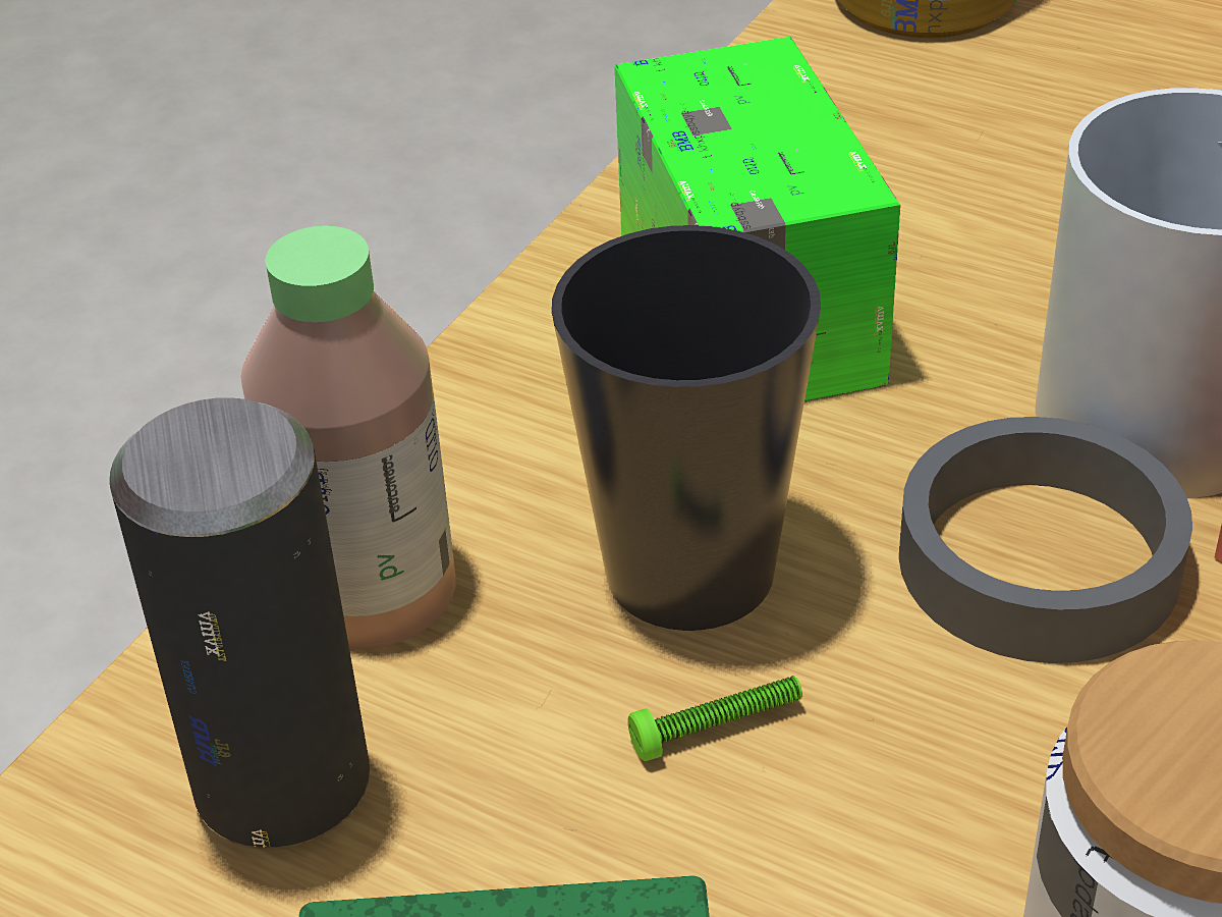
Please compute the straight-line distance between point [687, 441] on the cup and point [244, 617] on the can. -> roughly 14.1 cm
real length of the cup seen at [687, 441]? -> roughly 12.8 cm
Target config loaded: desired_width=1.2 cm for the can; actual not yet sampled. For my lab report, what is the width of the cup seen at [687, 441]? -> roughly 6.9 cm
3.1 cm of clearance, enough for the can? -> no
